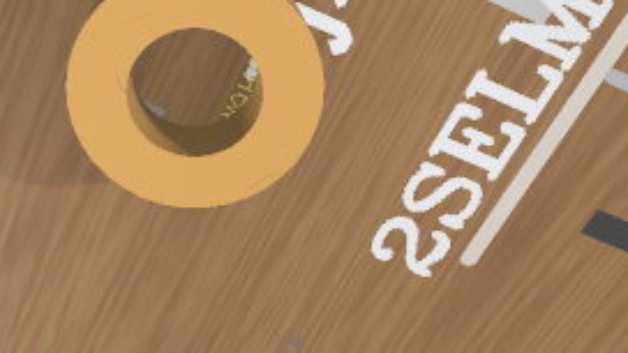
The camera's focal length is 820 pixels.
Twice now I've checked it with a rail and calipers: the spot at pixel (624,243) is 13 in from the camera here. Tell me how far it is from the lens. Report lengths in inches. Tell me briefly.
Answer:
You said it's 13 in.
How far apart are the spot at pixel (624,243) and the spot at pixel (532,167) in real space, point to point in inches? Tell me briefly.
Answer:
Straight line: 2 in.
